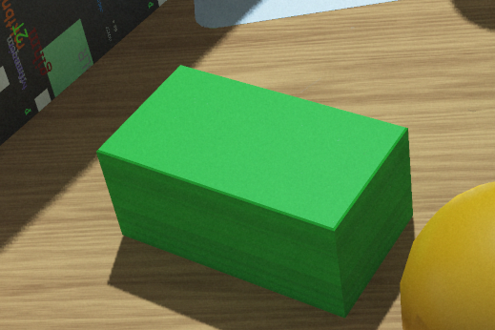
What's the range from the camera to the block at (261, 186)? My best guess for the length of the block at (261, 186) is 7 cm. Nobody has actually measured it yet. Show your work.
True span ≈ 9.7 cm
Edges: (120, 127), (401, 232)
Apparent span = √((401 − 120)² + (232 − 127)²) = 300 px
Focal length ≈ 1090 px
Depth = focal length × true span / apparent span = 1090 × 9.7 / 300 = 35.2 cm
